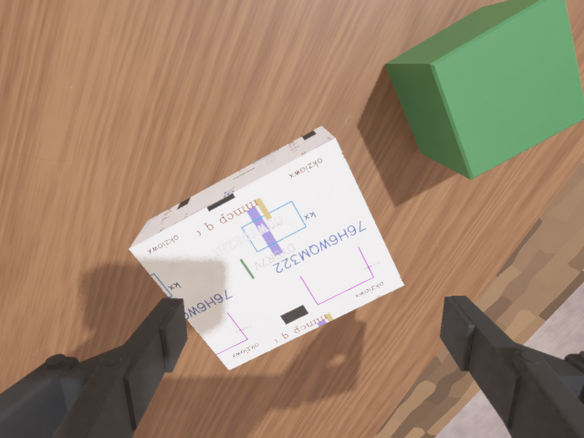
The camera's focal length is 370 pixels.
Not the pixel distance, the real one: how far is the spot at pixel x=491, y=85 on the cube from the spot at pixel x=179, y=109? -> 12.7 centimeters
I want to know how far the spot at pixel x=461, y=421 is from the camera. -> 152 centimeters
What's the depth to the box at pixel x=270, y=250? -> 16.2 centimeters
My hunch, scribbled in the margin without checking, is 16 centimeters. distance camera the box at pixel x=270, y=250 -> 16.2 centimeters
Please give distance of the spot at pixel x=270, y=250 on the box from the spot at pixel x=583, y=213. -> 18.8 centimeters
